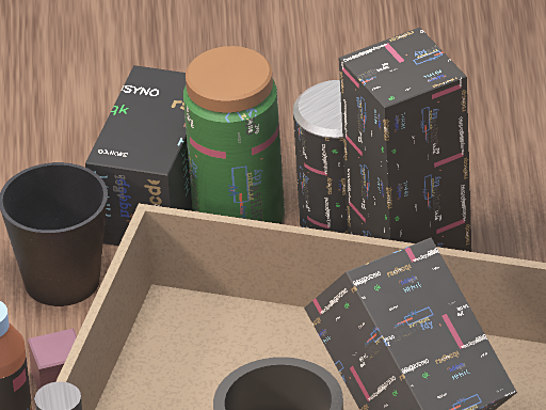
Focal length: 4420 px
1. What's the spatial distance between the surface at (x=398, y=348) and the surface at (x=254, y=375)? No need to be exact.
17 cm
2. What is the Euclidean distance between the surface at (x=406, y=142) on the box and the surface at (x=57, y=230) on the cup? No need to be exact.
27 cm
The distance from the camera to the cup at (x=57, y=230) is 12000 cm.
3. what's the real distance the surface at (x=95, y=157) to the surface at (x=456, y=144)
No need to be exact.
28 cm
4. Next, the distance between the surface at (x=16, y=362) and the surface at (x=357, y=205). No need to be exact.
29 cm
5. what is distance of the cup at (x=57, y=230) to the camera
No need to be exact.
It looks closer to 323 cm, so I'd double-check that 12000 cm.
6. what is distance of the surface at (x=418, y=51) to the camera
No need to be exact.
319 cm
